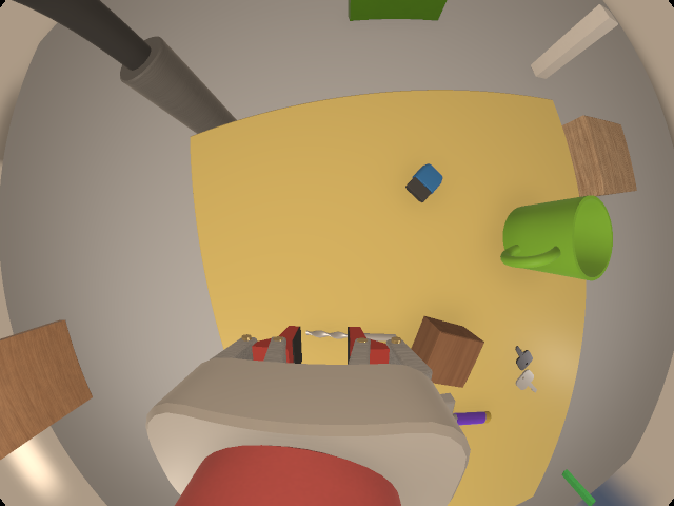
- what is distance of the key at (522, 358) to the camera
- 26 cm
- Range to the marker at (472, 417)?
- 25.4 cm
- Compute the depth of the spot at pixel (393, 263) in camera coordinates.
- 26 cm
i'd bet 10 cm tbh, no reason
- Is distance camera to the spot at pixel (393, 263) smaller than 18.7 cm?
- no
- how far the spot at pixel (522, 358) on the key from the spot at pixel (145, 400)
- 202.2 cm
